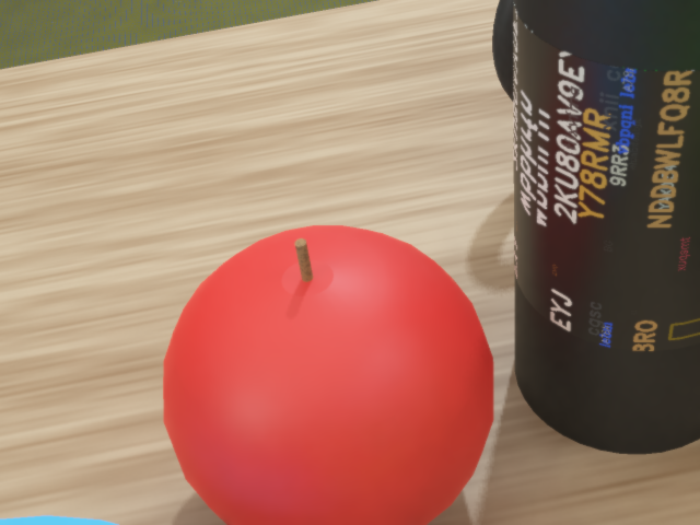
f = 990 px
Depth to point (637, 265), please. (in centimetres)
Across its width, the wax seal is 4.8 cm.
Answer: 21.1 cm
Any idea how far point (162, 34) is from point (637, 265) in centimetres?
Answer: 211.4 cm
